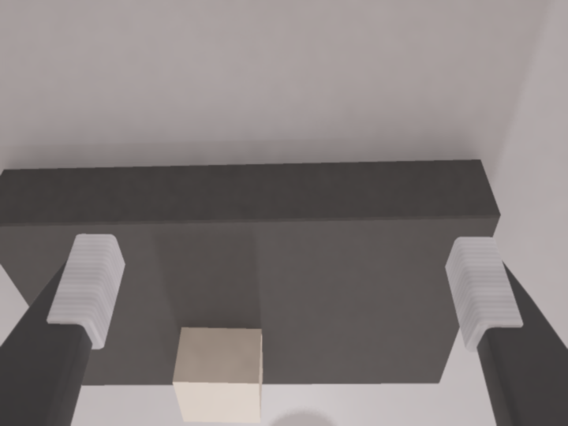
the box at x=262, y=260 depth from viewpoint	0.207 m.
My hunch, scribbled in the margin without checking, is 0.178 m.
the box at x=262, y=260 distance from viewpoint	0.207 m.
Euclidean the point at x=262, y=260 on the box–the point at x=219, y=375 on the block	0.057 m.
